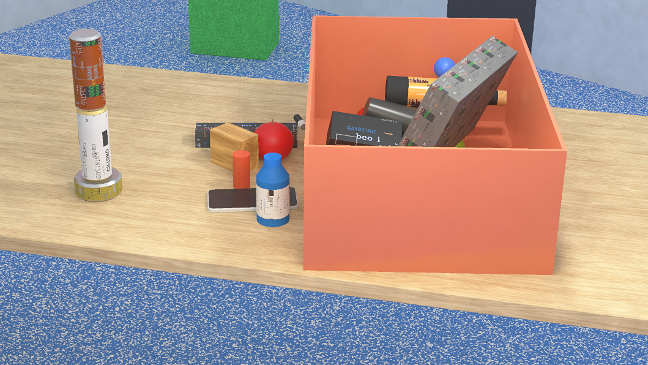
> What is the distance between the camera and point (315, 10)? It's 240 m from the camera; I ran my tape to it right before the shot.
I think there's been a mix-up: it looks like 5.41 m, not 240 m.
